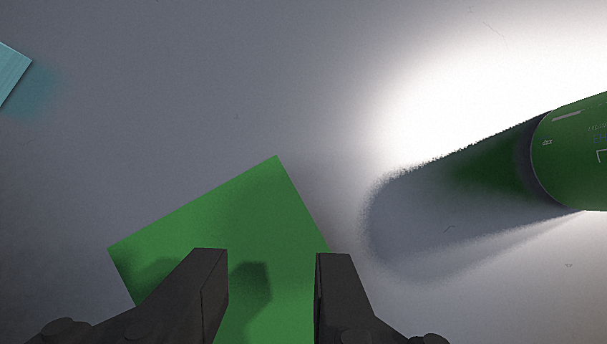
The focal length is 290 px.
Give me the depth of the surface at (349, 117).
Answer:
14.5 centimeters
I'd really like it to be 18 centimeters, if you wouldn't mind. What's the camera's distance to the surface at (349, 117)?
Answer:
14.5 centimeters
